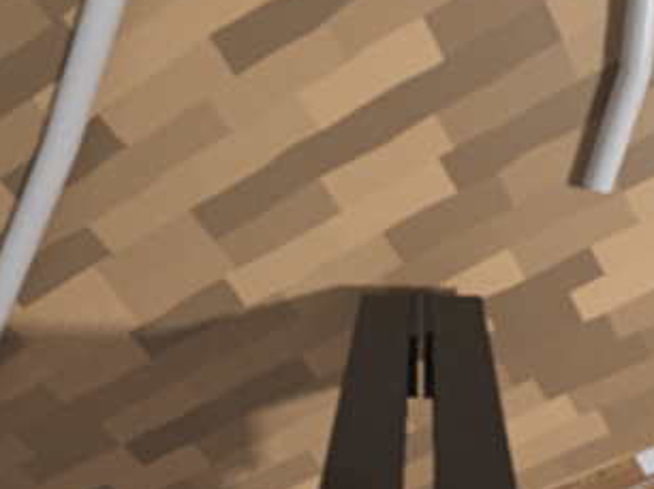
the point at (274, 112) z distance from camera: 133 mm
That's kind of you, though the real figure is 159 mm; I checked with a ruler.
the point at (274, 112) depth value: 159 mm
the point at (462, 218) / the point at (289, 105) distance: 58 mm
